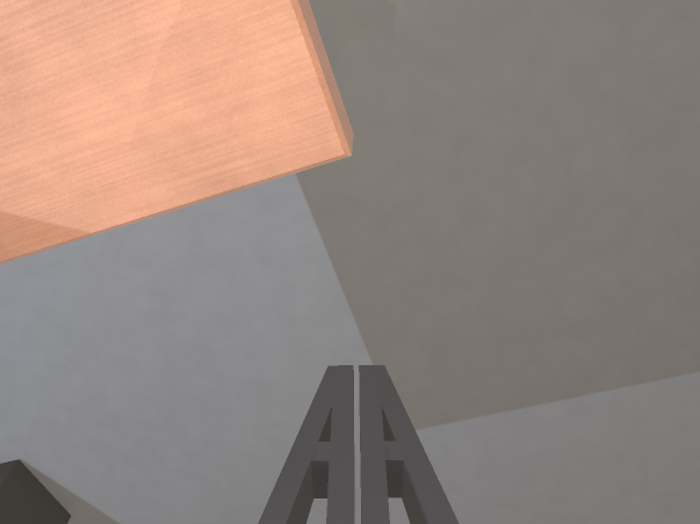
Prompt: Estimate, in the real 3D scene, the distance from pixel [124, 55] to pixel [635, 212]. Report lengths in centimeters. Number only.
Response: 110.3

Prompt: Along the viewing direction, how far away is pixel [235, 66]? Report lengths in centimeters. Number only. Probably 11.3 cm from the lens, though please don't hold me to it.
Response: 18

